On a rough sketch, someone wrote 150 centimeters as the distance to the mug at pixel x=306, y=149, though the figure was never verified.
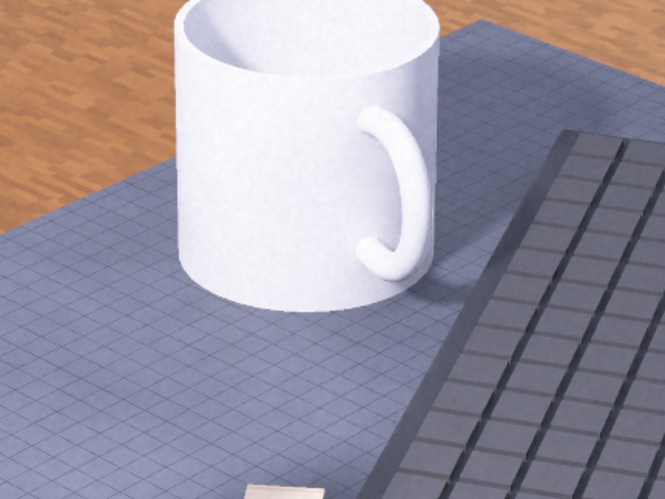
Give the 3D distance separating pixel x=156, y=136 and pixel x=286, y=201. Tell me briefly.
Roughly 184 centimeters in a straight line.
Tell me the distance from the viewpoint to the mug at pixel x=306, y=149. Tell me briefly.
108 centimeters from the camera.
